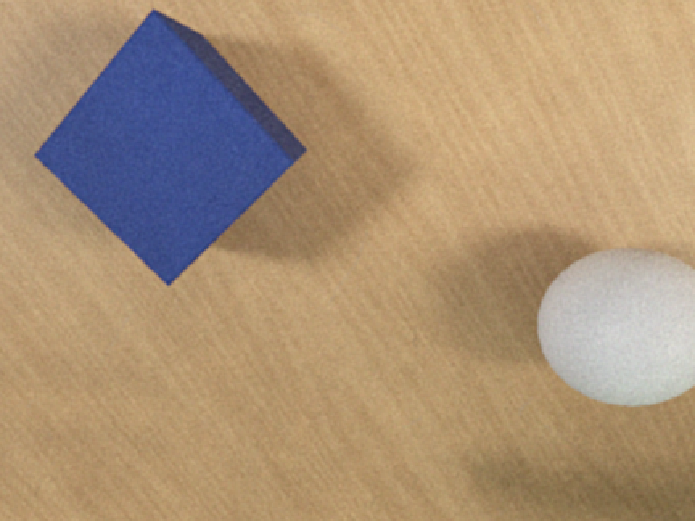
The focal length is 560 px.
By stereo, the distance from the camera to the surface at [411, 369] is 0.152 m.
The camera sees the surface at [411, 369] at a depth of 0.152 m.
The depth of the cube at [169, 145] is 0.102 m.
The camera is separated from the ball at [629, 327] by 0.114 m.
